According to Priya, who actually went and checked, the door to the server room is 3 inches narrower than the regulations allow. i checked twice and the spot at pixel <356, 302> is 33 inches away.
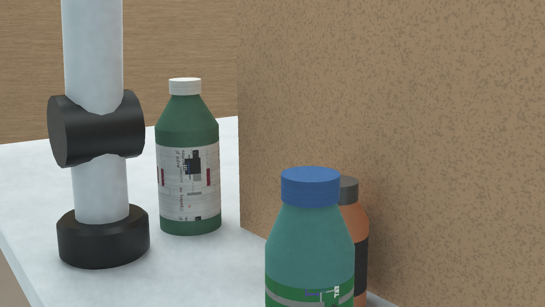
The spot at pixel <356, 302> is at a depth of 33 inches.
